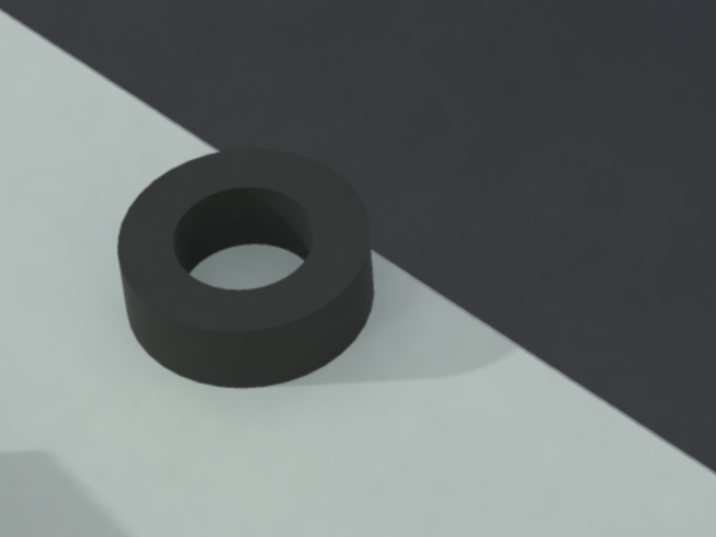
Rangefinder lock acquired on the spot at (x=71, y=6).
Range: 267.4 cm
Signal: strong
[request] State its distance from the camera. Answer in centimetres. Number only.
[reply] 267.4
